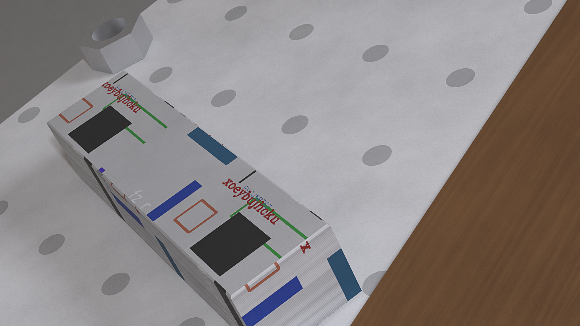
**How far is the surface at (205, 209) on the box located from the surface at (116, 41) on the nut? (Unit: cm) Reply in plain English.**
The distance is about 20.3 cm.

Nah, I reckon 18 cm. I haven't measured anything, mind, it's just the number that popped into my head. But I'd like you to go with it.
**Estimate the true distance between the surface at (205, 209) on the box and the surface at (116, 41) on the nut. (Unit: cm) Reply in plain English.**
About 20.3 cm, straight-line.

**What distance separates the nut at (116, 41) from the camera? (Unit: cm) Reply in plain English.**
66.8 cm or so.

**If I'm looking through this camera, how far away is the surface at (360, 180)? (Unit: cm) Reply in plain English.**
Maybe 52.9 cm.

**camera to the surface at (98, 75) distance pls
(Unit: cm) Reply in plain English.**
68.3 cm, roughly.

